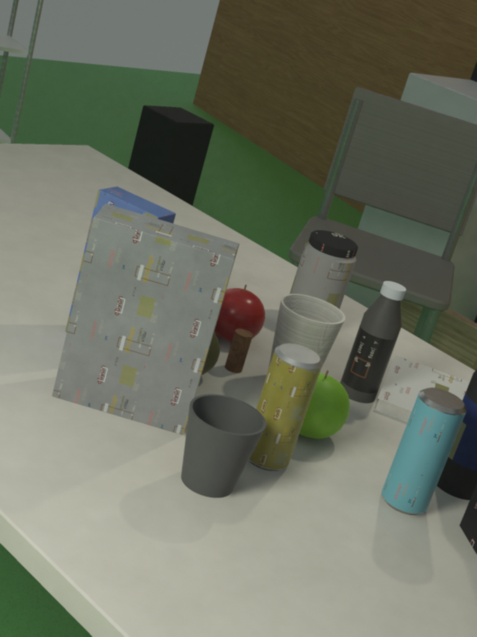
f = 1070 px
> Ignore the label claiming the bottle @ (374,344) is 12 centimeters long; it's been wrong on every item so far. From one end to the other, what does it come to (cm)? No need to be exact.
Maybe 16 centimeters.
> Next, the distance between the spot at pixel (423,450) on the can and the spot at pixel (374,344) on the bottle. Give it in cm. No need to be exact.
Just about 26 centimeters.
